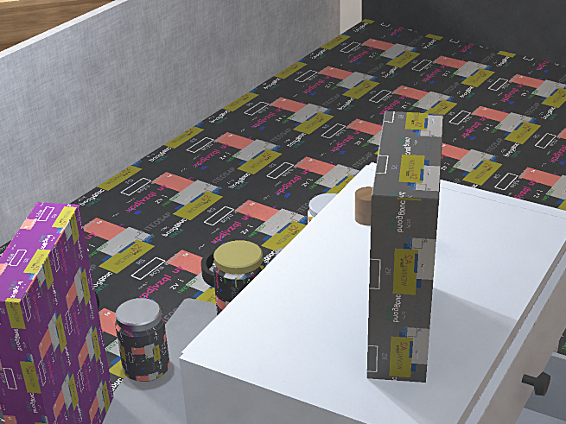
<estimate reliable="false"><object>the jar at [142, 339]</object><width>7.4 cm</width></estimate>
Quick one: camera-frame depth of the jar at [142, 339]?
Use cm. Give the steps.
Physical size ≈ 6.7 cm
Edge pixels: (119, 343), (166, 335)
Apparent size = sqrt((166 - 119)^2 + (343 - 335)^2) = 48 px
Focal length ≈ 1010 px
Distance from the camera = focal length * physical size / apparent size = 1010 * 6.7 / 48 = 141.0 cm
